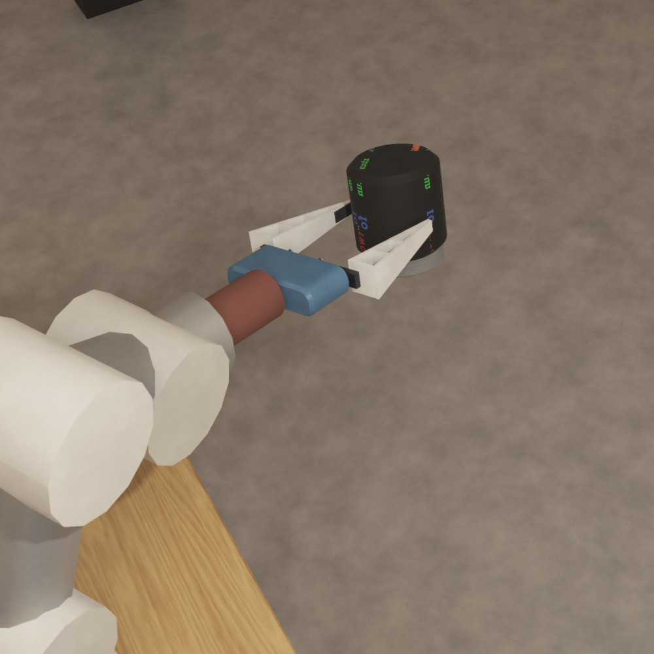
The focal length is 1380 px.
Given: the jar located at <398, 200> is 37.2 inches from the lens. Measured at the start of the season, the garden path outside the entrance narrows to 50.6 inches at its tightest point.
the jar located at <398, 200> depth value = 37.2 inches
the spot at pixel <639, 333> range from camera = 74.4 inches
